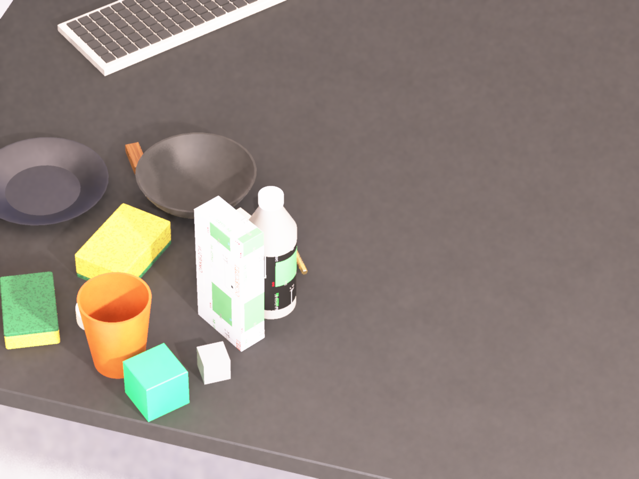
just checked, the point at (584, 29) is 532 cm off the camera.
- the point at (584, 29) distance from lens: 532 cm
